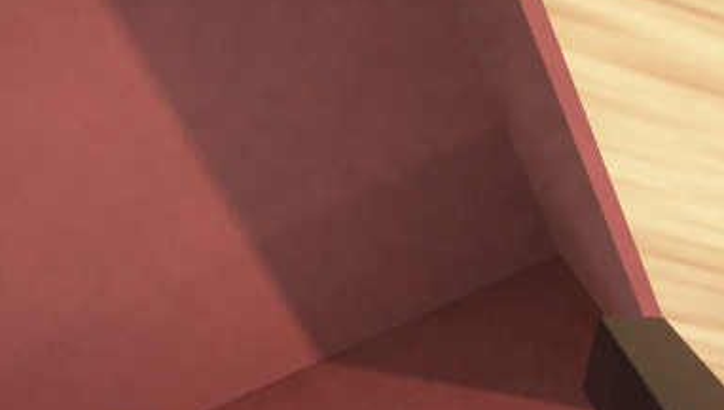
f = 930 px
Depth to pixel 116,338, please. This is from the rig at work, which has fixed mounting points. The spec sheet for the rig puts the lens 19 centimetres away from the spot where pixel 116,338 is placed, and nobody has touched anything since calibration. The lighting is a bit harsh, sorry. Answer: 19 centimetres.
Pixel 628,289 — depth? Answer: 13.9 centimetres.
